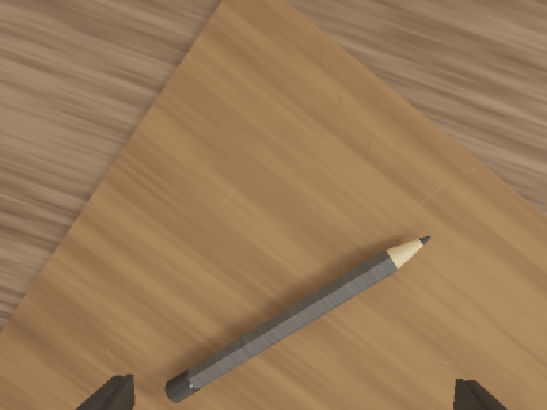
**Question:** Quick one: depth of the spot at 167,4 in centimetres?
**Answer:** 15.9 cm

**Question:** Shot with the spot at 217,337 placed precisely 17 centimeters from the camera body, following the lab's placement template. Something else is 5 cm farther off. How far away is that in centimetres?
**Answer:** 22 cm

